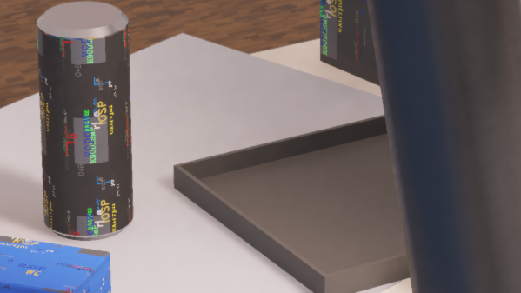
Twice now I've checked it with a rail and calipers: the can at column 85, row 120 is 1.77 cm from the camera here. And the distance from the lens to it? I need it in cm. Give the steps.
1.77 cm can't be right, so I'll go by the picture.
Actual size ≈ 14.0 cm
Edges: (81, 2), (90, 240)
Size in the image = sqrt((90 - 81)^2 + (240 - 2)^2) = 238 px
Focal length ≈ 3020 px
Distance from the camera = focal length * actual size / size in the image = 3020 * 14.0 / 238 = 177.6 cm
